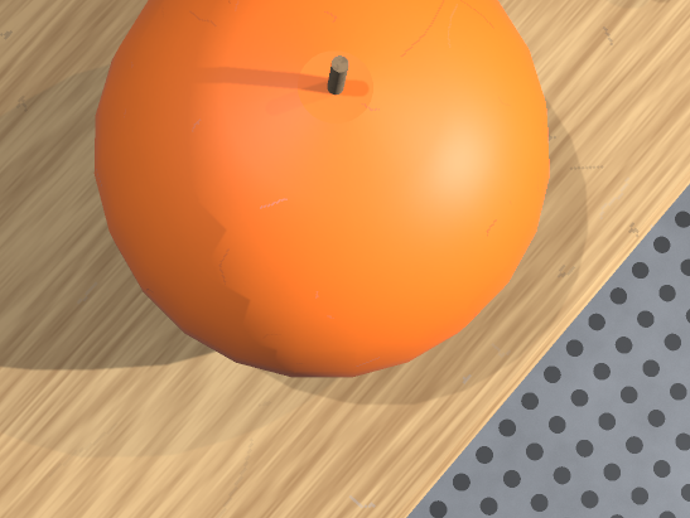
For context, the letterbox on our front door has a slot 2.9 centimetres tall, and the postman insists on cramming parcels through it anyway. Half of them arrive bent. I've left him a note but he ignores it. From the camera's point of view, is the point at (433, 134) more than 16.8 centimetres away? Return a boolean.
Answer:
true
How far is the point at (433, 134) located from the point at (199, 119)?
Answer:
about 3.5 centimetres
